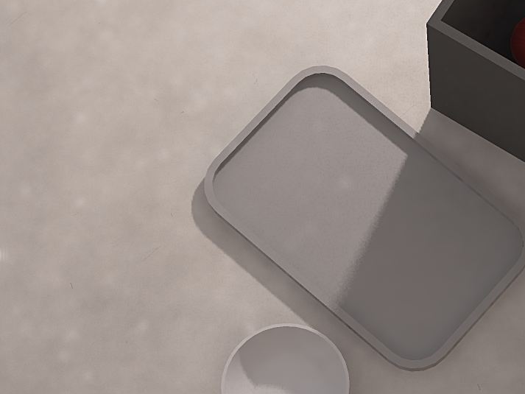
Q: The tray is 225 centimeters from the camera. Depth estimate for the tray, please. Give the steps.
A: Distance from the camera ≈ 225.0 cm (given)
So the depth is 225.0 cm.
